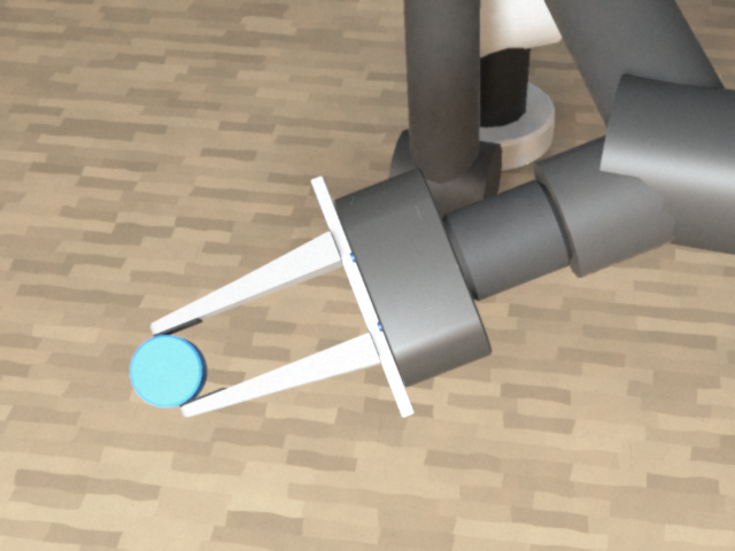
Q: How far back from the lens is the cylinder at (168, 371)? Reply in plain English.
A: It's about 26.8 inches away.
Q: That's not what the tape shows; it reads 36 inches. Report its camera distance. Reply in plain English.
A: That's 36 inches.
